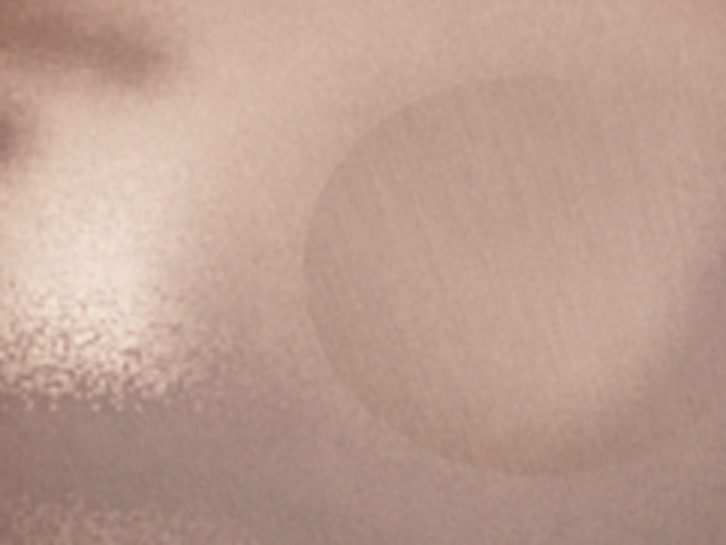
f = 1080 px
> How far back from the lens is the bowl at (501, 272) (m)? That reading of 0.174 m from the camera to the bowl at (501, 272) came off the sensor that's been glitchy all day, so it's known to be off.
Around 0.184 m
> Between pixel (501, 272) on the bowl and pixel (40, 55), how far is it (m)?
Around 0.076 m
